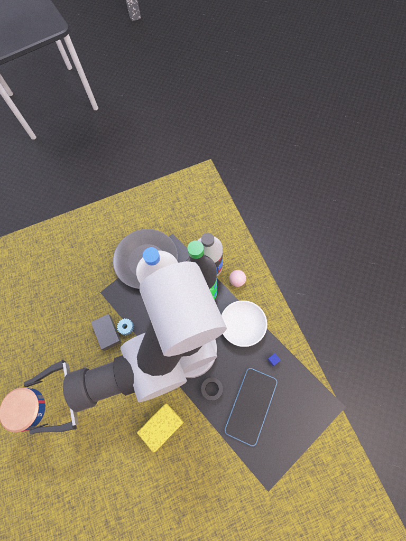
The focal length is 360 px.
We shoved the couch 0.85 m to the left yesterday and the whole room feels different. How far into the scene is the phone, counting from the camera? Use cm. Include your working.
Real size ≈ 15.8 cm
Edges: (239, 440), (263, 374)
Size in the image = √((263 - 239)² + (440 - 374)²) = 70 px
Depth = focal length × real size / size in the image = 360 × 15.8 / 70 = 81.3 cm
